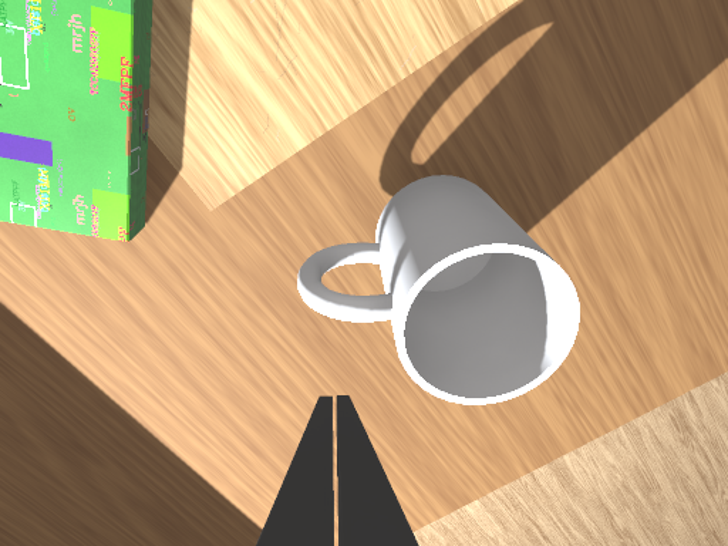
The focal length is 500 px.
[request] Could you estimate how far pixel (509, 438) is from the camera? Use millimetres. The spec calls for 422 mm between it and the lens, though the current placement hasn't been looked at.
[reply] 322 mm
